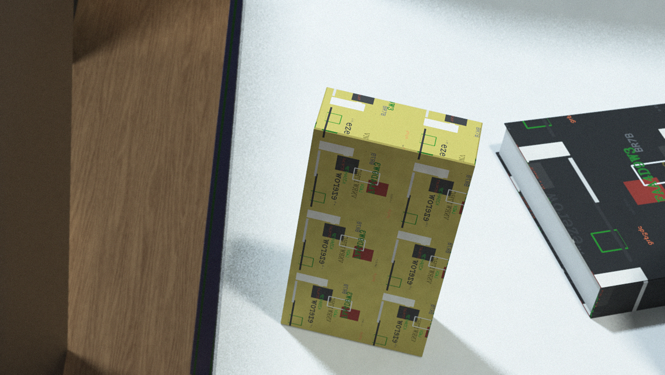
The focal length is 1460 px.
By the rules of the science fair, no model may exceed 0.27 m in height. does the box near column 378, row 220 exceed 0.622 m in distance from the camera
Yes
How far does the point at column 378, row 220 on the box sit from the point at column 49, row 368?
About 0.698 m
